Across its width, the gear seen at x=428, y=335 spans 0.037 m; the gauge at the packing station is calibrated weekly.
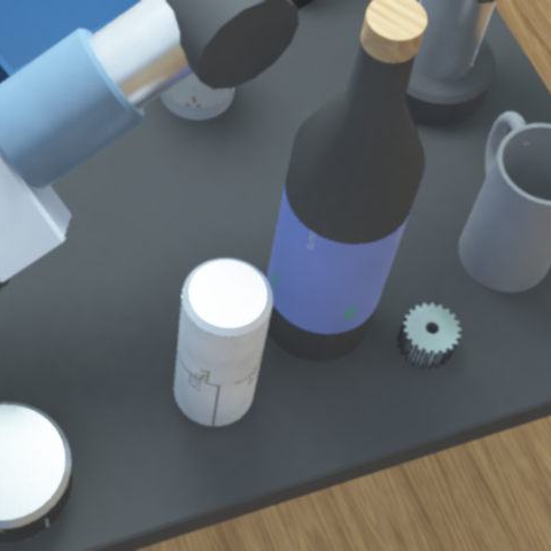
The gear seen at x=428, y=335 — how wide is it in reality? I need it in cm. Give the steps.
Physical size = 3.7 cm (your figure)
Answer: 3.7 cm
